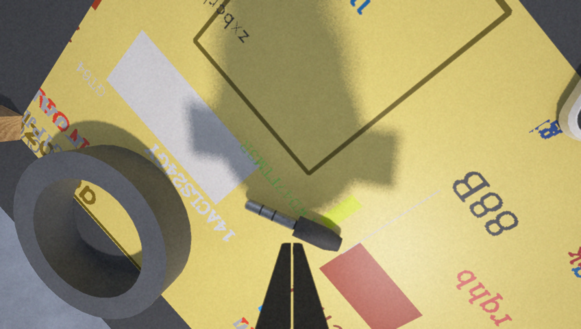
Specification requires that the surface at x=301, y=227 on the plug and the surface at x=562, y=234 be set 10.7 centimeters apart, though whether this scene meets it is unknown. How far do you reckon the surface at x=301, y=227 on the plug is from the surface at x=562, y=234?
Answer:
12 centimeters
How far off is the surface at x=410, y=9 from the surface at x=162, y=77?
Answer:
12.9 centimeters
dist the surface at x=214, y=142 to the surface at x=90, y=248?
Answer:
12.9 centimeters
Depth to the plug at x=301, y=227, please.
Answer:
13.8 centimeters
